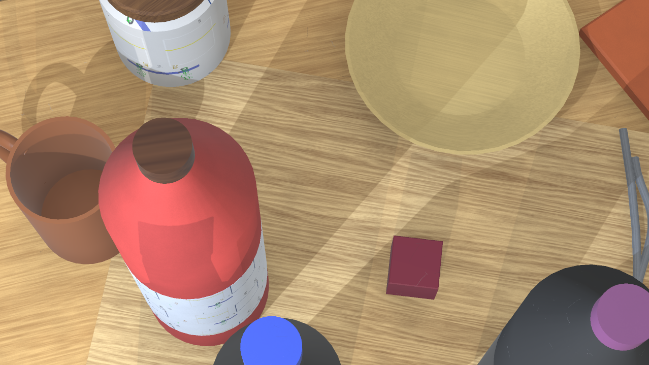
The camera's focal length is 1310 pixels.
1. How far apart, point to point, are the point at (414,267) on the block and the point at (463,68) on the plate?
17.2 centimetres
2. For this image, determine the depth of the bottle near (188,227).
69.4 centimetres
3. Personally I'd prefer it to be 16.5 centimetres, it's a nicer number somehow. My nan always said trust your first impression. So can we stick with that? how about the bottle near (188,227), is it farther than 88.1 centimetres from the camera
no
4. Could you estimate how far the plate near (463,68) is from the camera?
100 centimetres
